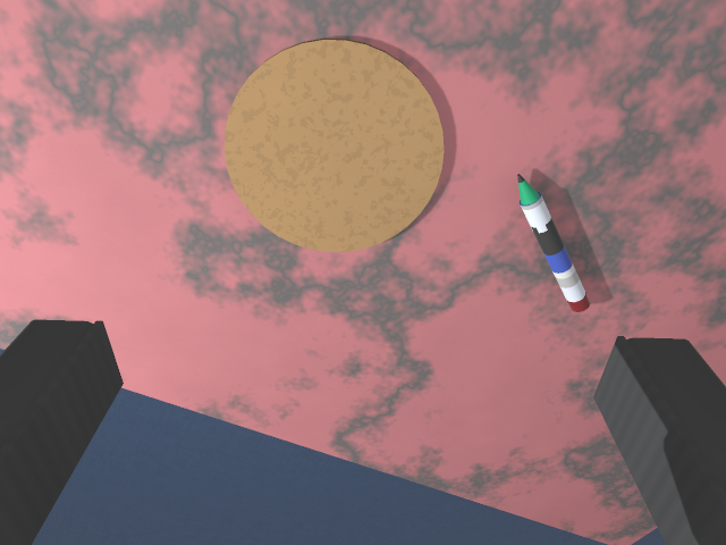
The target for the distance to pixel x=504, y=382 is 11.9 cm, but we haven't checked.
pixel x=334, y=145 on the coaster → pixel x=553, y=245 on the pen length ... 12 cm
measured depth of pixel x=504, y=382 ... 31.8 cm
